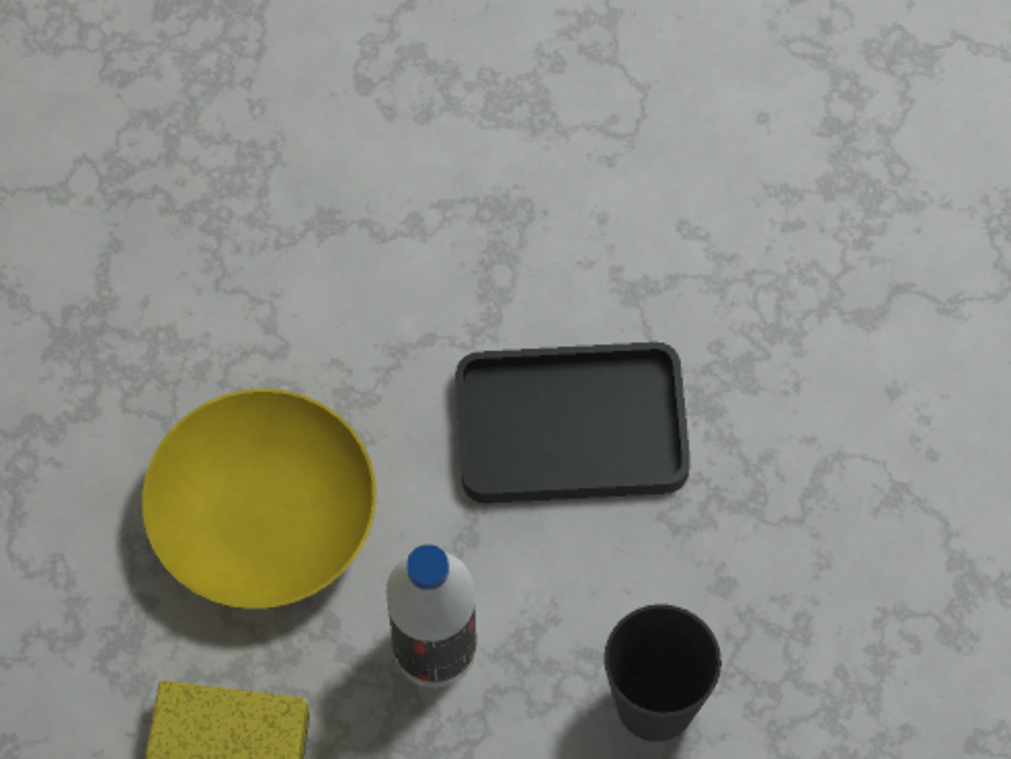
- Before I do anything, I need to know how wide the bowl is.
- 0.18 meters
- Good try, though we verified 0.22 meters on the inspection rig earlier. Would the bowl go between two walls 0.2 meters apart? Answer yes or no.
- No.
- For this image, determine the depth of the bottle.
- 2.32 meters.
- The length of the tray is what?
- It's 0.22 meters long.
